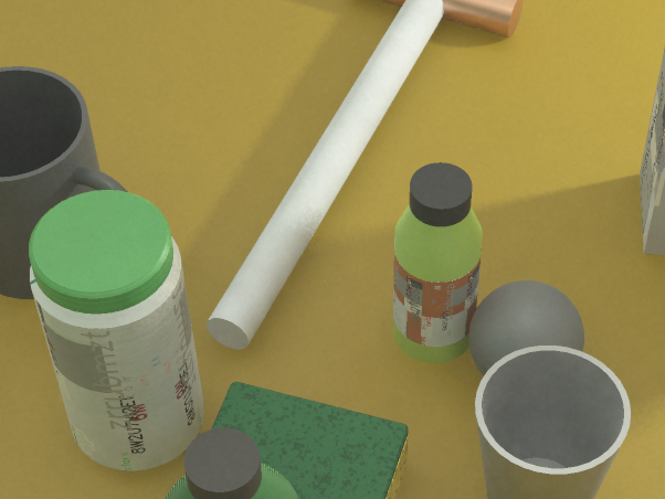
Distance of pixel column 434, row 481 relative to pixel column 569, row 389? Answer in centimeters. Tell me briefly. Straight line: 8.7 cm.
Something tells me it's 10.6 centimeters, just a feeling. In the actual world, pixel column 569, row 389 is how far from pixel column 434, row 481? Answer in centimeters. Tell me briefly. About 8.7 cm, straight-line.
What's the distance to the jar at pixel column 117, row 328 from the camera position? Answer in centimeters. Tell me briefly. It's 68.8 cm away.
